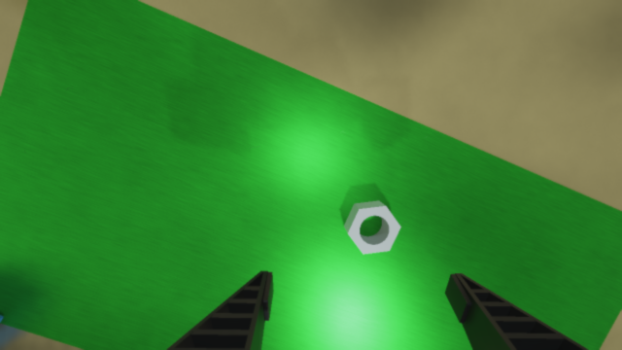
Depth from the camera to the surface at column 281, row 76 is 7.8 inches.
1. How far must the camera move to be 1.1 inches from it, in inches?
6.7 inches
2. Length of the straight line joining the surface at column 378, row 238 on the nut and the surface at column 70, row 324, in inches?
9.3 inches
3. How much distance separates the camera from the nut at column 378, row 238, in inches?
8.1 inches
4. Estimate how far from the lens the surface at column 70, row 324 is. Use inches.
8.4 inches
